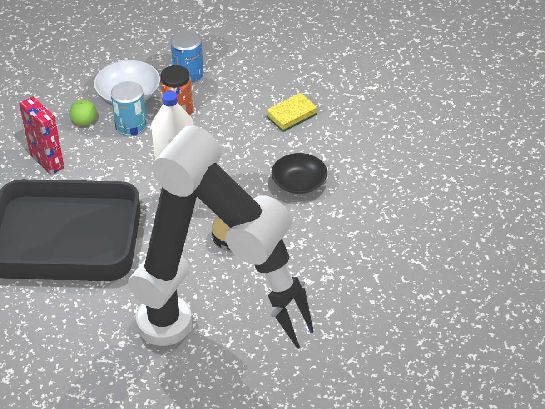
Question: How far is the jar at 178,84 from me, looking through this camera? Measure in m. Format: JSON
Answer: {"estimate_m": 2.89}

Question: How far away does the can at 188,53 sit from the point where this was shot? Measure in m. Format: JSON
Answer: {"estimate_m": 2.99}

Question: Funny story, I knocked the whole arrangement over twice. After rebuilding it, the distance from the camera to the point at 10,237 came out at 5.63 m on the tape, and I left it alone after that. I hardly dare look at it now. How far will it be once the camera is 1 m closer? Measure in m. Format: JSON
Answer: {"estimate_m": 4.63}

